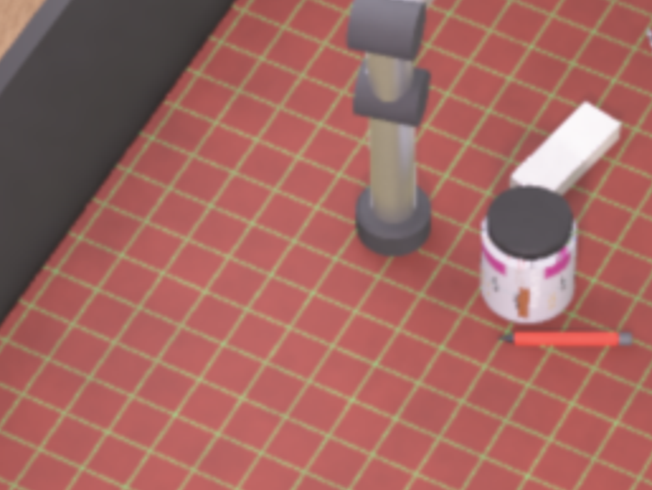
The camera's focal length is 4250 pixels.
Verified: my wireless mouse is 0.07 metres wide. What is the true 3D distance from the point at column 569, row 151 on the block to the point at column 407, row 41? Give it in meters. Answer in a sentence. Between the point at column 569, row 151 on the block and the point at column 407, row 41, the distance is 0.35 metres.
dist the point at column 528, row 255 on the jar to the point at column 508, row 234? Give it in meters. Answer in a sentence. From the point at column 528, row 255 on the jar to the point at column 508, row 234 it is 0.03 metres.
